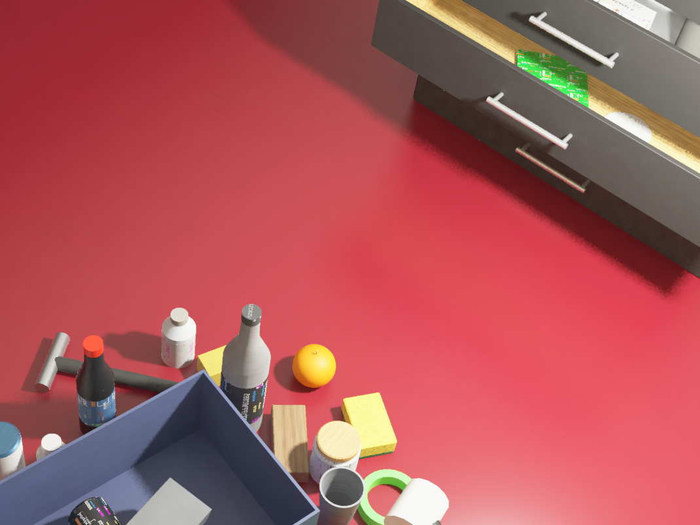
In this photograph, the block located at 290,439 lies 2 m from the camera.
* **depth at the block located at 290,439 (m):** 2
